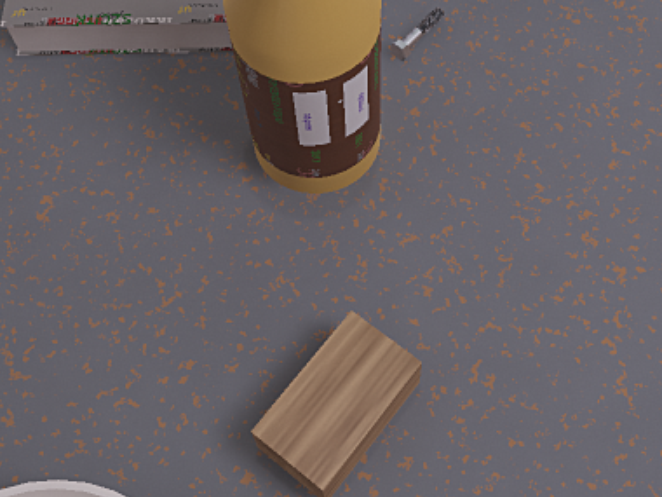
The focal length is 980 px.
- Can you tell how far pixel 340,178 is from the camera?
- About 435 mm.
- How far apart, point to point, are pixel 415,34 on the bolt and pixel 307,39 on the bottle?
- About 137 mm.
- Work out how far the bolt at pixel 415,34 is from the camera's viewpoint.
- About 468 mm.
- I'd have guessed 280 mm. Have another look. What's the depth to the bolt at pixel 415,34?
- About 468 mm.
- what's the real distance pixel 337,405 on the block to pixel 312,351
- About 42 mm.
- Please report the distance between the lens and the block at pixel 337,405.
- About 375 mm.
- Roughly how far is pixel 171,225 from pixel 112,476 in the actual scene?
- About 110 mm.
